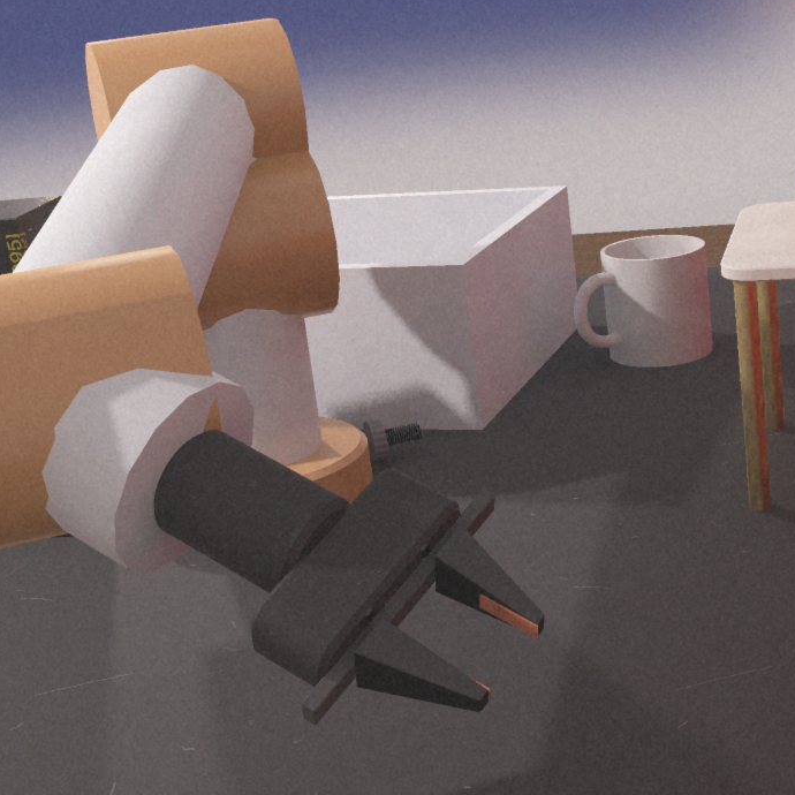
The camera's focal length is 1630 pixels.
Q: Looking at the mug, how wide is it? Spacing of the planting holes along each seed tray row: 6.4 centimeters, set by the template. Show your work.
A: Distance ≈ 124.1 cm
Edges: (574, 307), (707, 297)
Span in the image = √((707 − 574)² + (307 − 297)²) = 133 px
Real span = distance × span in the image / focal length = 124.1 × 133 / 1630 = 10.1 cm
